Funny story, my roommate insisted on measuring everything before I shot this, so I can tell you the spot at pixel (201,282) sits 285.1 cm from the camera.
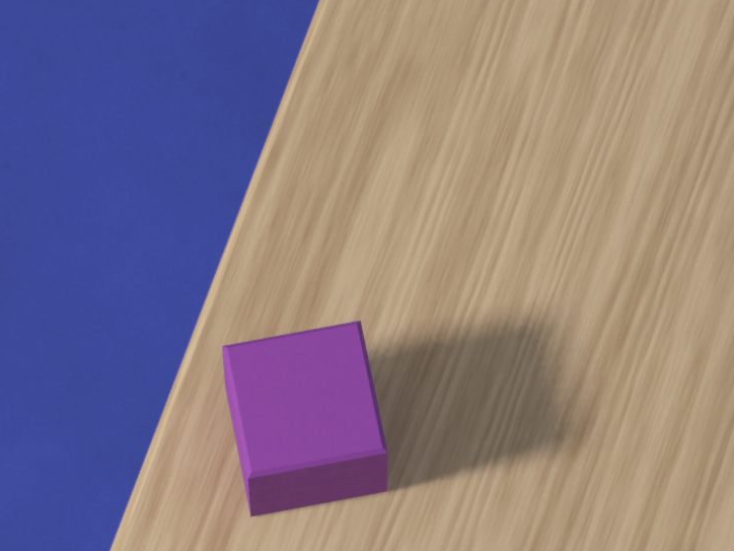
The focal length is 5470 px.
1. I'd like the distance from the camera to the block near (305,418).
156.7 cm.
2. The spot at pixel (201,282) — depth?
285.1 cm, going by the figure you gave.
